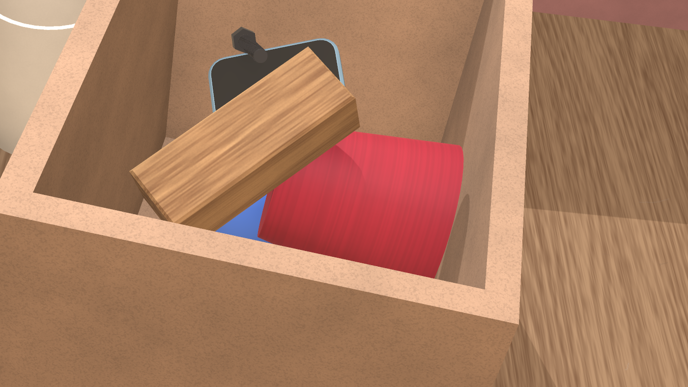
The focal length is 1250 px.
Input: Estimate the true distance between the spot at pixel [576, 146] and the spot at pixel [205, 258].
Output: 47.6 cm
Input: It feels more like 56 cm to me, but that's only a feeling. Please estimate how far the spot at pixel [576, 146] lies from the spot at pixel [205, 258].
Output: 47.6 cm
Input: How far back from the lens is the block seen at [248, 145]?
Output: 53.7 cm
